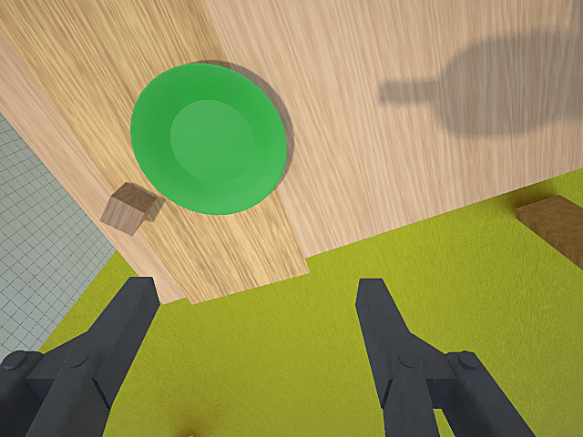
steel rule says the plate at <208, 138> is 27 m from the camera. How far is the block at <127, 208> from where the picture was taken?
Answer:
0.4 m
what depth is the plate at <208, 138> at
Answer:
Roughly 0.397 m. The 27 m figure must have the wrong number or unit.
